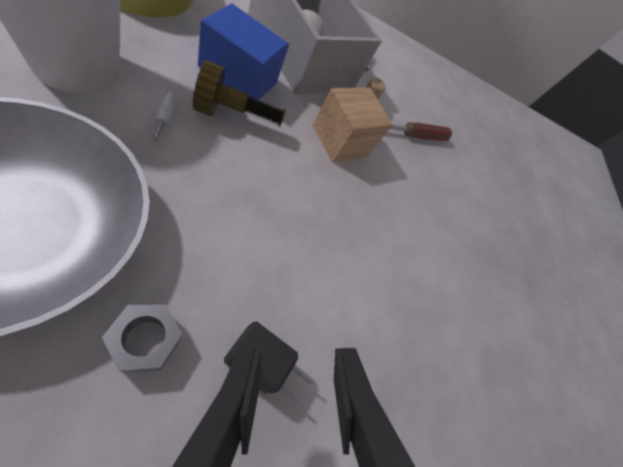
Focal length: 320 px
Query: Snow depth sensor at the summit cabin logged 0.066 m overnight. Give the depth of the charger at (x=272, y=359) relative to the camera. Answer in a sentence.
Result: I'd estimate 0.172 m.
